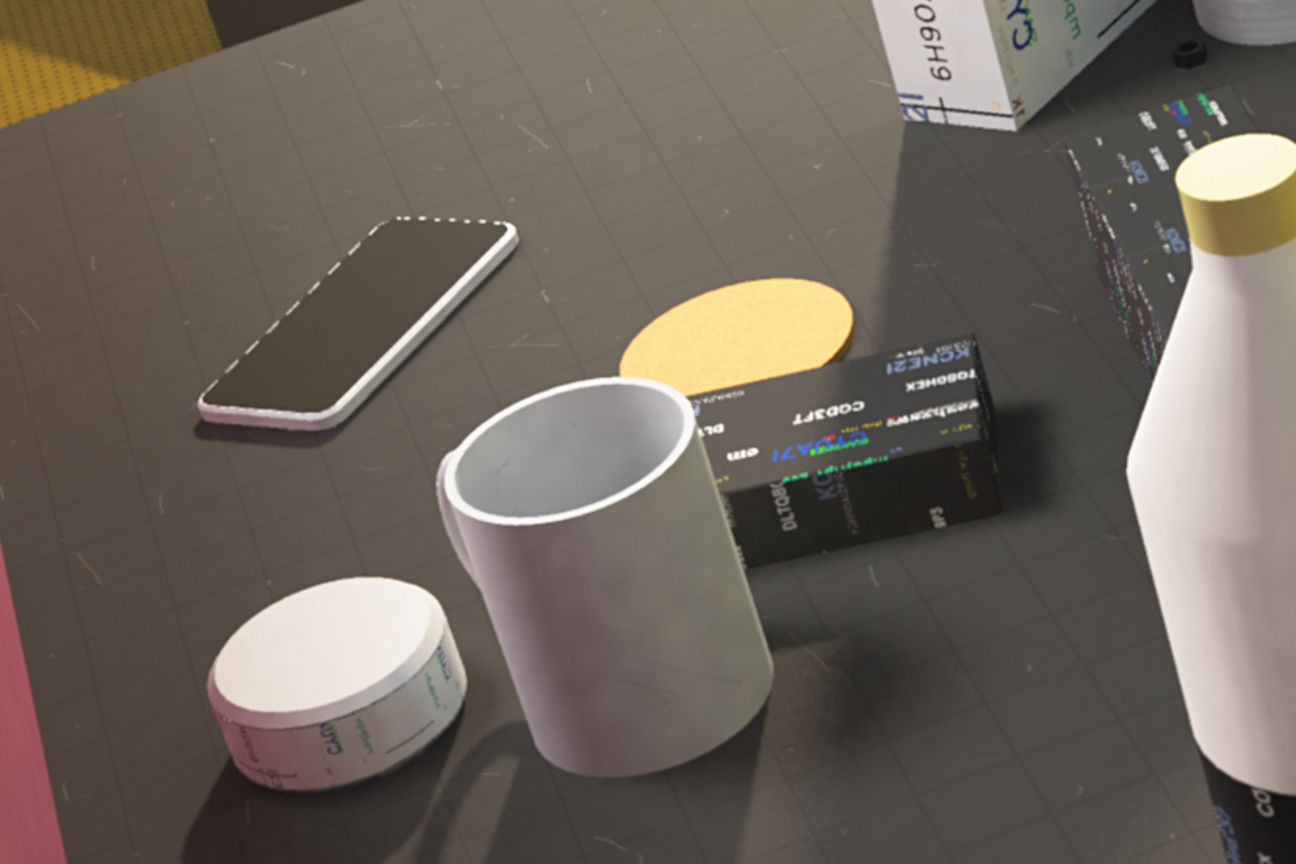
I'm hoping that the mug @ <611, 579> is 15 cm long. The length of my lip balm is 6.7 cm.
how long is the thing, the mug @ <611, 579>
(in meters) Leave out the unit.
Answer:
0.13
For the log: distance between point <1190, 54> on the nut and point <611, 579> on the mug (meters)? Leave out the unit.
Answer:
0.47
